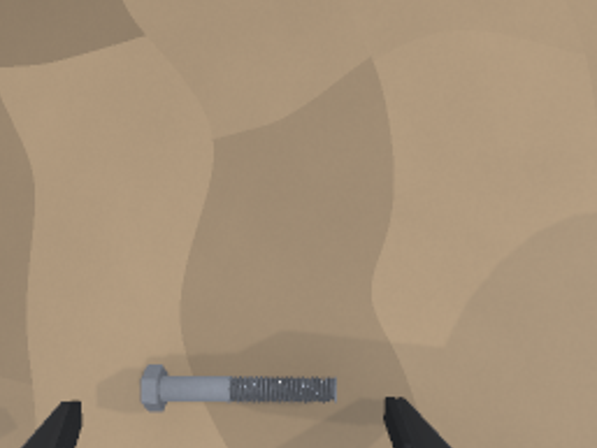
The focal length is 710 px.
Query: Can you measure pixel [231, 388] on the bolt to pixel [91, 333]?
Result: 3.2 cm
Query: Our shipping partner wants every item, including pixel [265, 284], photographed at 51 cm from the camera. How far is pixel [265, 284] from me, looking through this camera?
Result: 14 cm
